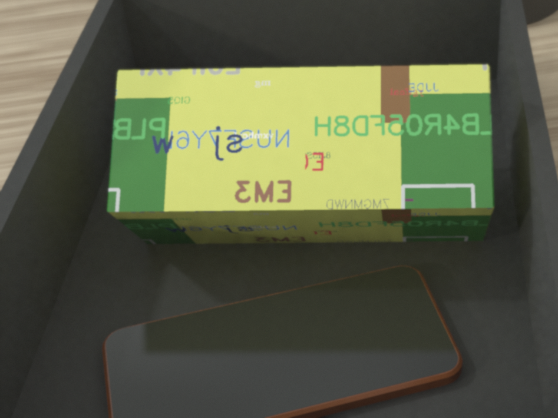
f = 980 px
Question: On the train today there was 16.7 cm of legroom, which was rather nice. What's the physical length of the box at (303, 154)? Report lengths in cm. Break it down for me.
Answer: Depth ≈ 47.1 cm
Opposite edges: (111, 156), (492, 152)
Size in pixels = √((492 − 111)² + (156 − 152)²) = 381 px
True size = depth × size in pixels ÷ focal length = 47.1 × 381 ÷ 980 = 18.3 cm
